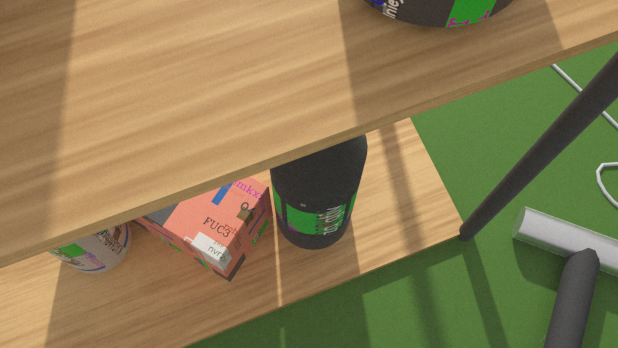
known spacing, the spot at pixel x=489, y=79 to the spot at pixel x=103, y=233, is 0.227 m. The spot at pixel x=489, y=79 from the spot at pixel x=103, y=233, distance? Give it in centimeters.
22.7 cm
